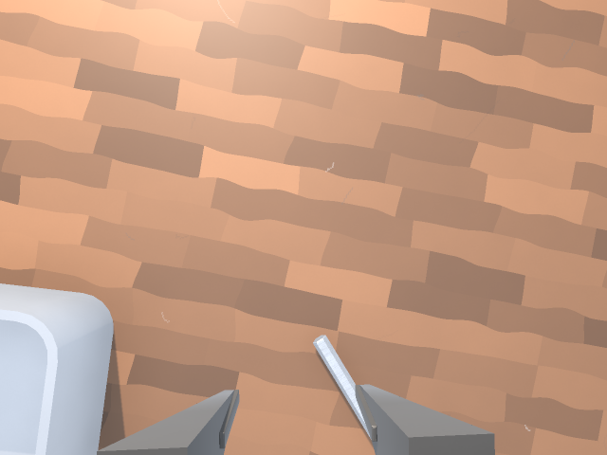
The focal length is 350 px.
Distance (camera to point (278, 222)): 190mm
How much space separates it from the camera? 190mm
